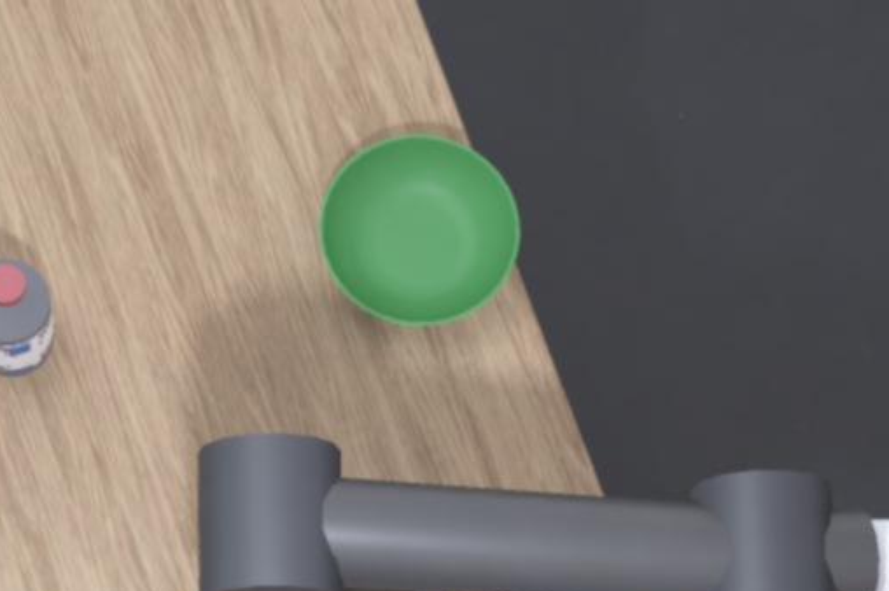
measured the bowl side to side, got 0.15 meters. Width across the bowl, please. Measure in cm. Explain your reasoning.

Physical size ≈ 15.0 cm, as given
No estimate is needed, so the answer is 15.0 cm.
